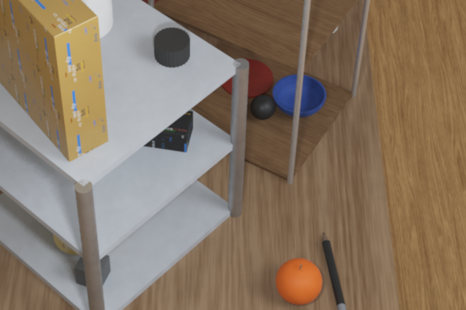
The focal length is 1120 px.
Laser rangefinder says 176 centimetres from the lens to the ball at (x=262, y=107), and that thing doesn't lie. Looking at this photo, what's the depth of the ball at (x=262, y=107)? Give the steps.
Distance ~ 176.0 cm (as stated)
Answer: 176.0 cm
